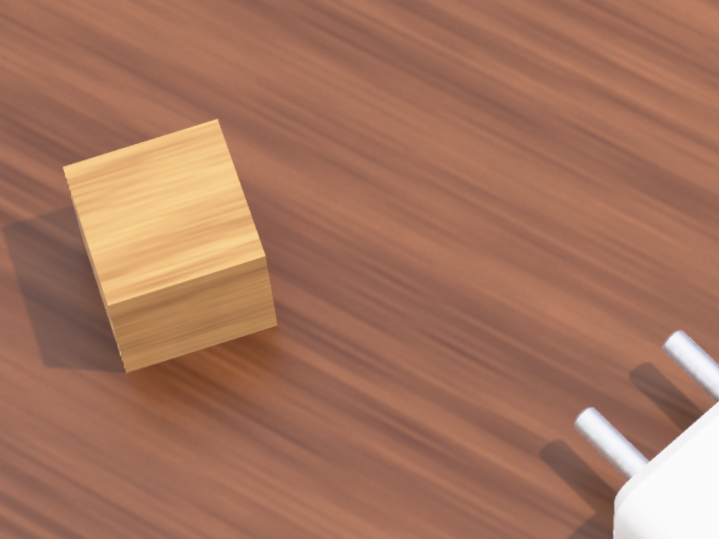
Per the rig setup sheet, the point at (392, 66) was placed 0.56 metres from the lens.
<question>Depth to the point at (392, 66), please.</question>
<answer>0.56 metres</answer>
